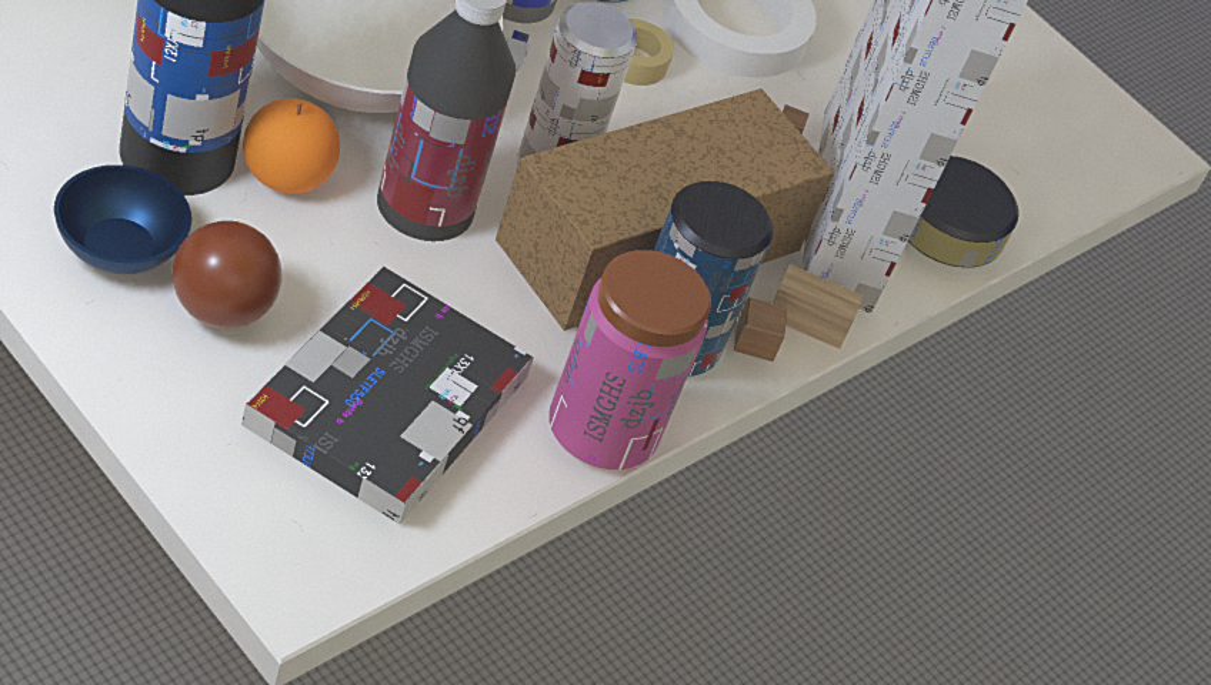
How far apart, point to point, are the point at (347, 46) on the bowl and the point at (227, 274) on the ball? Somewhere around 0.3m.
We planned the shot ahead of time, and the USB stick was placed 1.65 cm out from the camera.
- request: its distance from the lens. Roughly 1.65m. The 1.65 cm figure must have the wrong number or unit.
